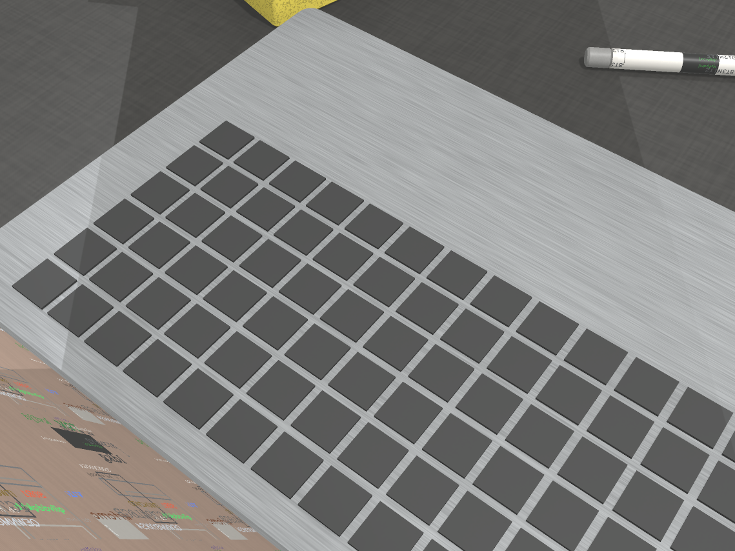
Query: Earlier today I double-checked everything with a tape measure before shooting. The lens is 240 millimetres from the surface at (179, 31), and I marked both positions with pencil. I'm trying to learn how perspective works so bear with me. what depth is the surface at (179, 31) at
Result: 240 millimetres
